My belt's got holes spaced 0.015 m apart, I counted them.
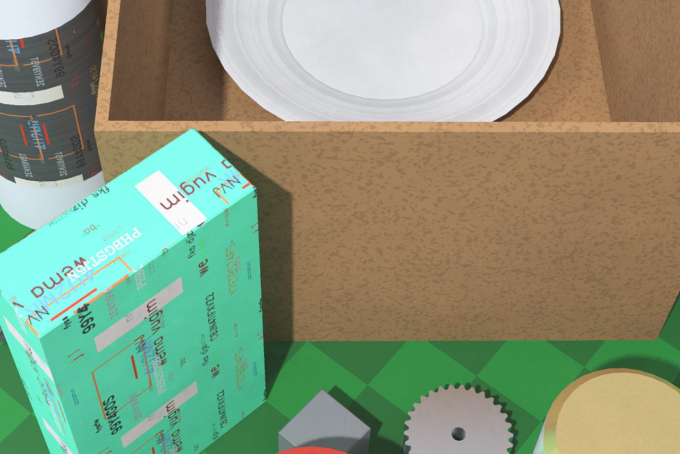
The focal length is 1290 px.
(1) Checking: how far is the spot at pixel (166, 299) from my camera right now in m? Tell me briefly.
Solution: It's 0.486 m away.
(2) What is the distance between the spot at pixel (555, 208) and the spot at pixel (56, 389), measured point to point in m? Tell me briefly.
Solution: 0.222 m
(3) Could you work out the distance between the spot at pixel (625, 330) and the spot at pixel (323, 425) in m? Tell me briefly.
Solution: Roughly 0.164 m.
